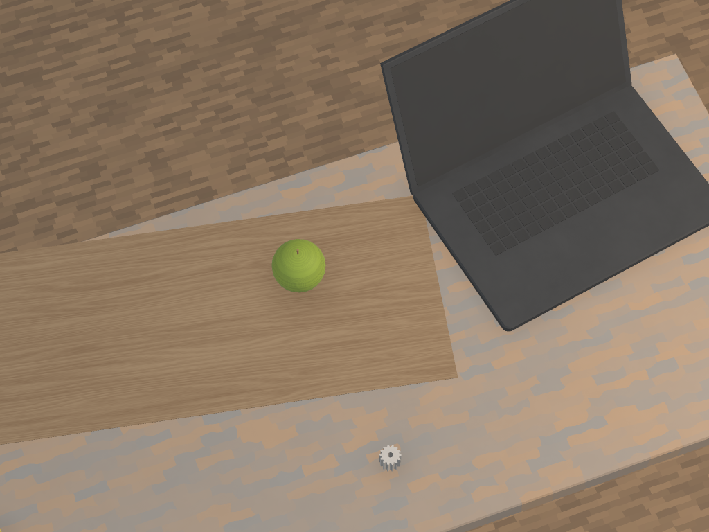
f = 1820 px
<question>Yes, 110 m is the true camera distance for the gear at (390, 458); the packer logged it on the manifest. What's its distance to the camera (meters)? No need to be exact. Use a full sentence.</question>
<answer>About 2.3 m, going by the photo. Is 110 m a typo?</answer>
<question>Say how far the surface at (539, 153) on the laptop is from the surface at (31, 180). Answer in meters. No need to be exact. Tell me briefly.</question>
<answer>About 1.2 m.</answer>
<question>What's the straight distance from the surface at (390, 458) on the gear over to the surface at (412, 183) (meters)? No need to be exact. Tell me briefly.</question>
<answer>My estimate is 0.4 m.</answer>
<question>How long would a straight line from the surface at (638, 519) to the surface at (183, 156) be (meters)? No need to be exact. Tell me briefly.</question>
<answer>My estimate is 1.1 m.</answer>
